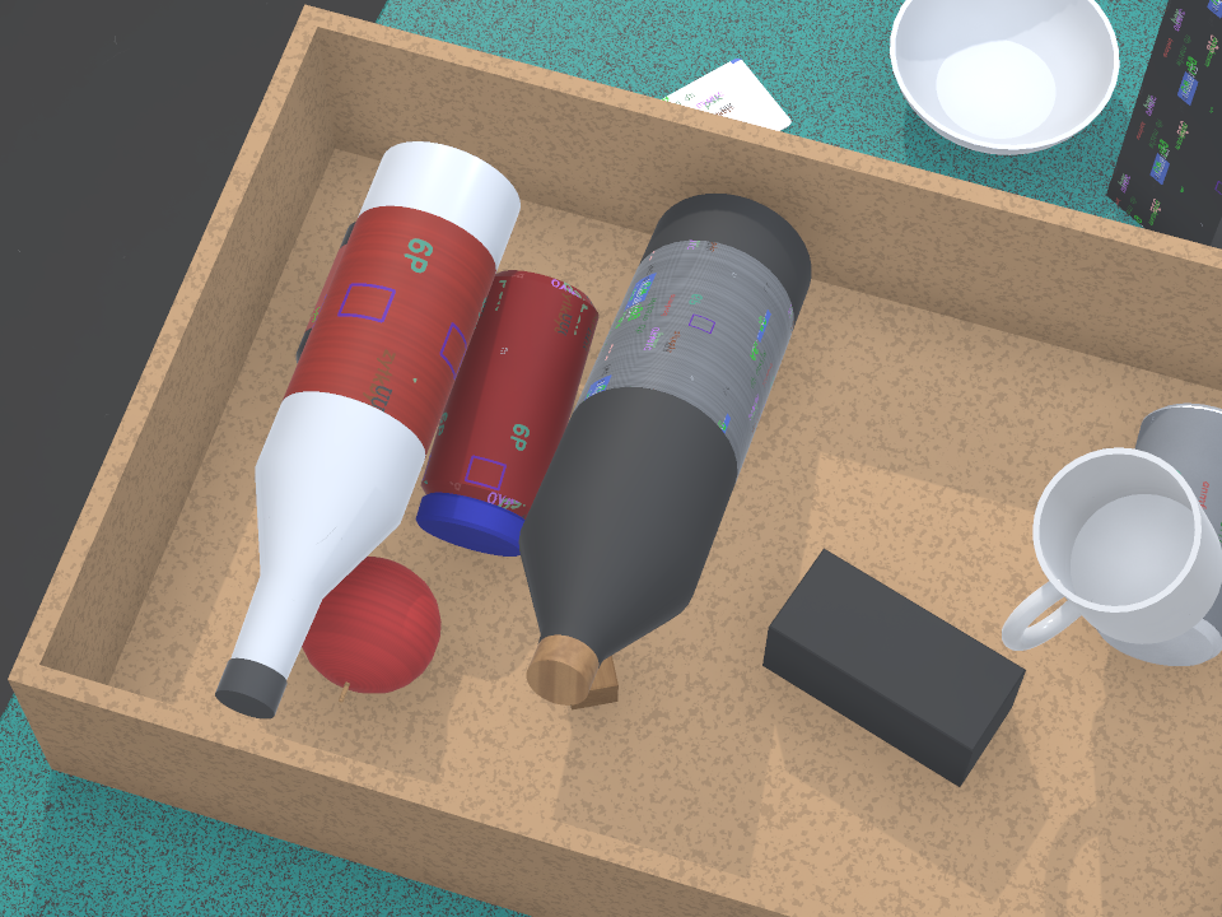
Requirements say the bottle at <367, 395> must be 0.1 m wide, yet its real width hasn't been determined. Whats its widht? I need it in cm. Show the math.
Distance from the camera ≈ 136.5 cm
Opposite edges: (281, 404), (423, 460)
Apparent size = √((423 − 281)² + (460 − 404)²) = 153 px
Focal length ≈ 2790 px
True size = distance from the camera × apparent size ÷ focal length = 136.5 × 153 ÷ 2790 = 7.5 cm
